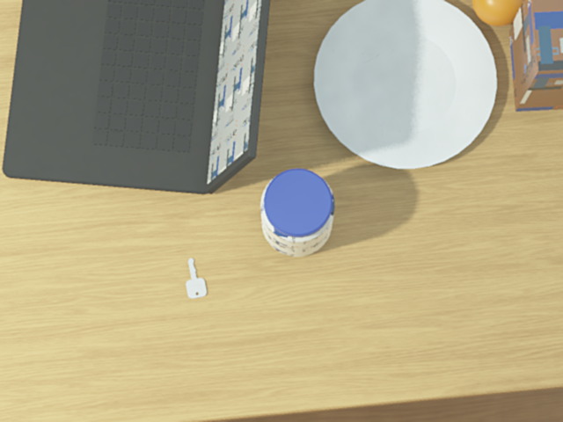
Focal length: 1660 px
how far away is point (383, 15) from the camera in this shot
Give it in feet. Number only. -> 6.3
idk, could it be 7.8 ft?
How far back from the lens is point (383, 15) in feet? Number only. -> 6.3
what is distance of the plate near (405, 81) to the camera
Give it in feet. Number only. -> 6.3
